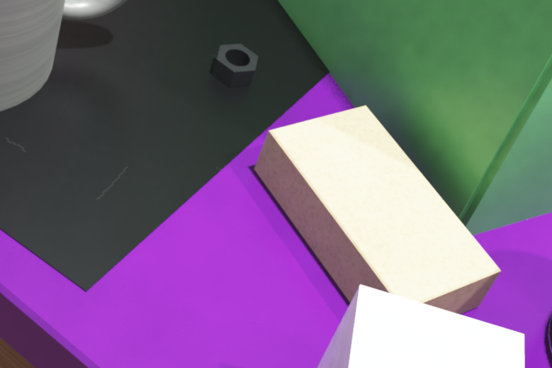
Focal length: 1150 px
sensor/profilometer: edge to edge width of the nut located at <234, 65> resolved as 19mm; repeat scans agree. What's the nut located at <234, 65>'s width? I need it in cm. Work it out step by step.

Physical size ≈ 1.9 cm (as stated)
So the width is 1.9 cm.
